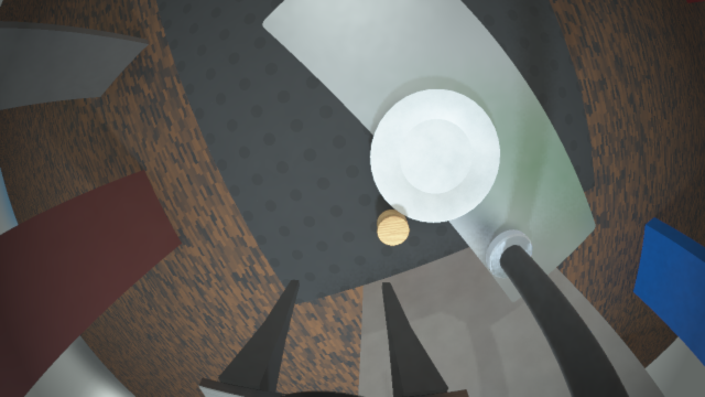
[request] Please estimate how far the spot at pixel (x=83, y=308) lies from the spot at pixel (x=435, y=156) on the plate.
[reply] 123.8 cm.
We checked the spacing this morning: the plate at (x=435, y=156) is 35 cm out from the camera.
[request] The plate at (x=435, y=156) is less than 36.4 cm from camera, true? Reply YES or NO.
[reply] YES.
